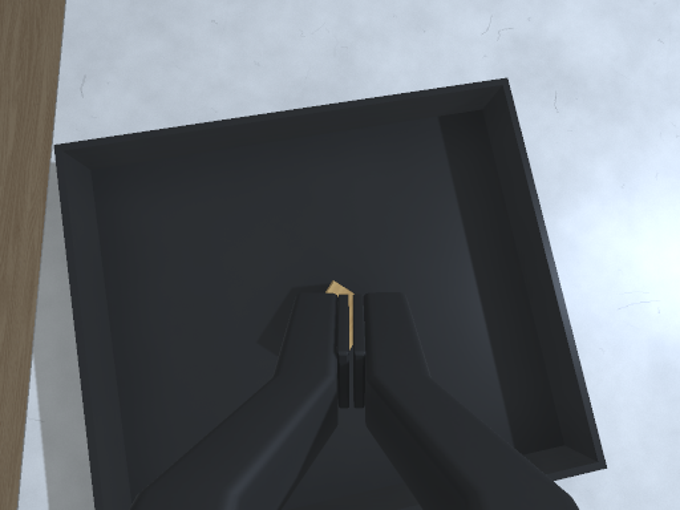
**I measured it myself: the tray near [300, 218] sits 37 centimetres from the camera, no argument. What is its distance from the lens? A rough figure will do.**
37 centimetres

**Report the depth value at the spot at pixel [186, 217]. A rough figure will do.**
36 centimetres

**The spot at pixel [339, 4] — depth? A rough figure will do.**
40 centimetres

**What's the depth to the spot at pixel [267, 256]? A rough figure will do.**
36 centimetres

